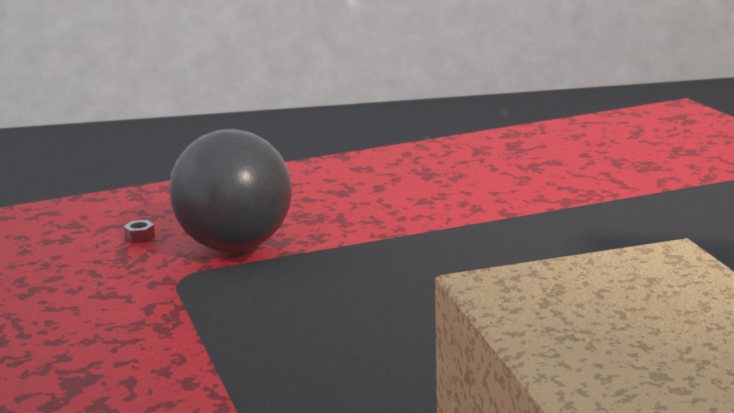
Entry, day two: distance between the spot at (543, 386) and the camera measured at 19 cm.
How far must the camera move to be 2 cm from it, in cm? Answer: 17
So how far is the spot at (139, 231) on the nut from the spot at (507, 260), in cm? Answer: 13.4
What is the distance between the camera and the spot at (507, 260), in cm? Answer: 41.4
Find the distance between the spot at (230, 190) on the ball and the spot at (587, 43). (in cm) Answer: 336.8
